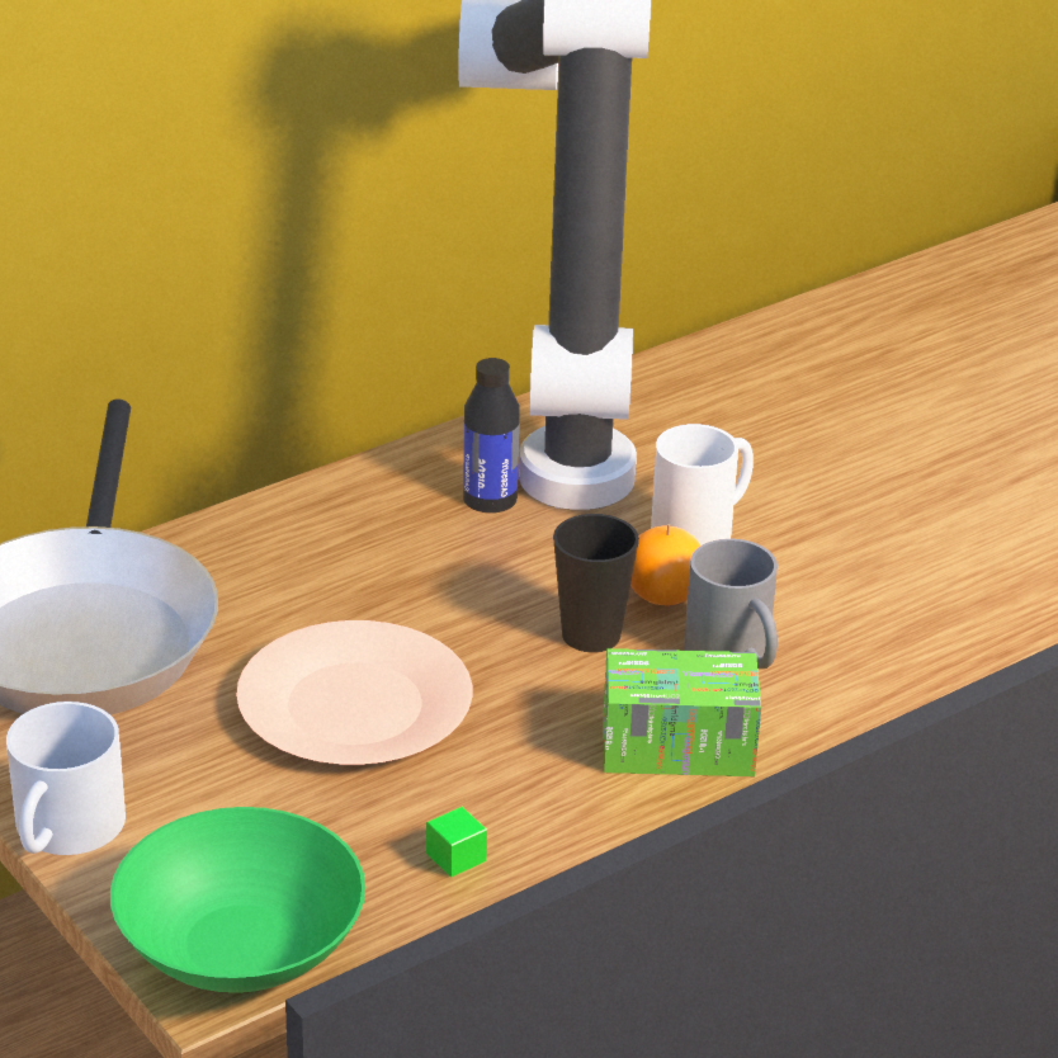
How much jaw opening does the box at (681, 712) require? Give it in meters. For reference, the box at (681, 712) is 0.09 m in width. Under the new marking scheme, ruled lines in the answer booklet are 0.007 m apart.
0.09

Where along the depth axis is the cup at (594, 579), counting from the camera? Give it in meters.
1.65

